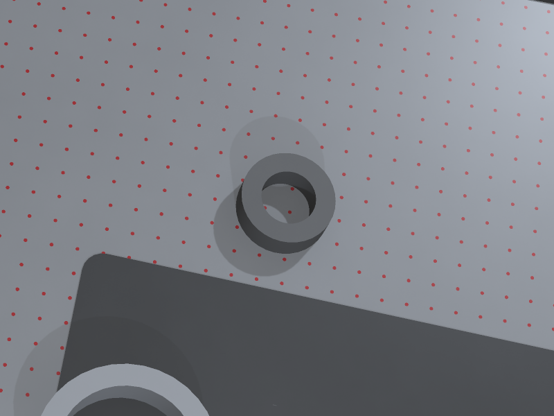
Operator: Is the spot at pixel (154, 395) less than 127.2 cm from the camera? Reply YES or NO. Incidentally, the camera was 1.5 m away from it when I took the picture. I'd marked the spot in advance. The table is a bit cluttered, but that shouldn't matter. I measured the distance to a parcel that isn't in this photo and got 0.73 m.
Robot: NO.
